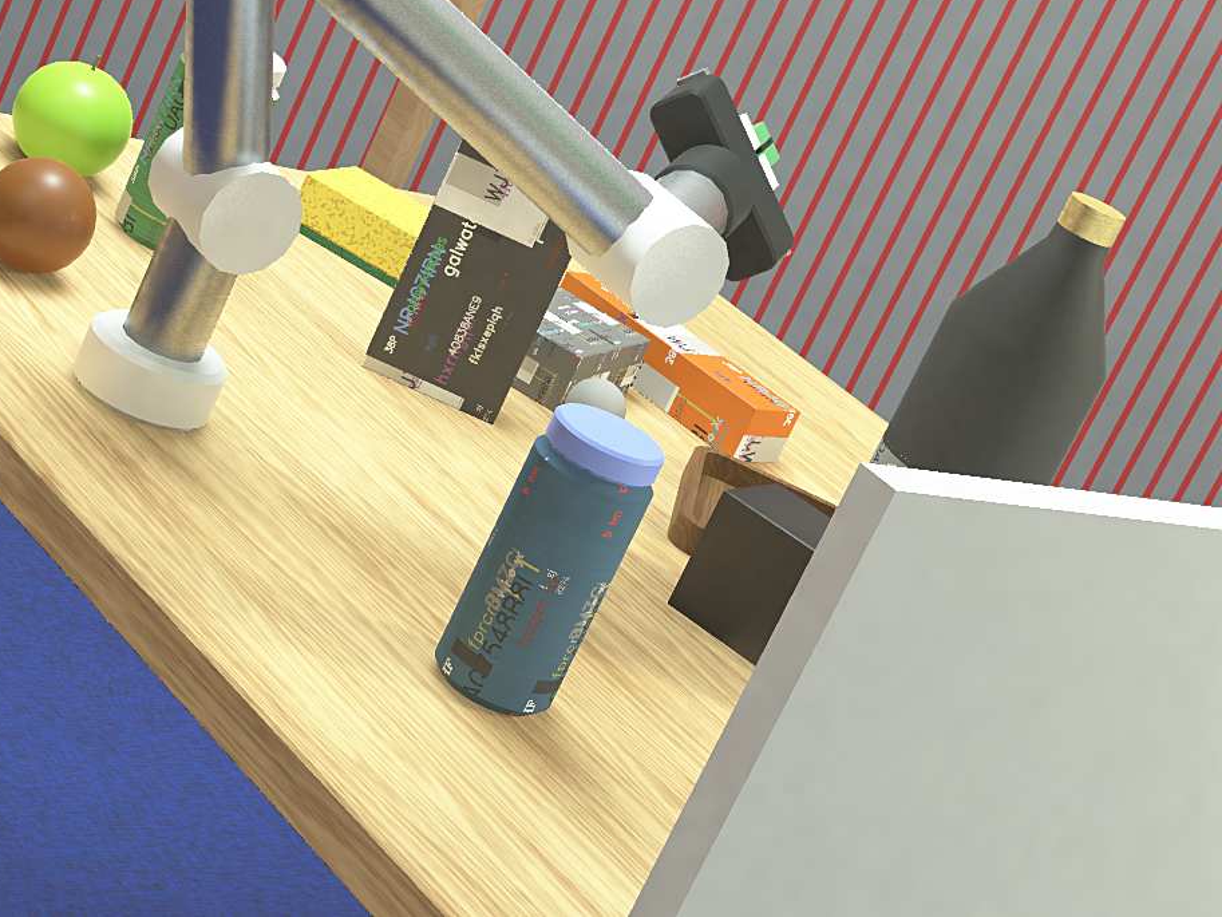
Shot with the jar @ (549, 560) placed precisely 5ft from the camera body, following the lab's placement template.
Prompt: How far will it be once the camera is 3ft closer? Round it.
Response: 2ft

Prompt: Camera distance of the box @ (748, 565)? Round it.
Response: approximately 6ft

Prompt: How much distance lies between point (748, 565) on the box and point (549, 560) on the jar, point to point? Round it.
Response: approximately 1ft

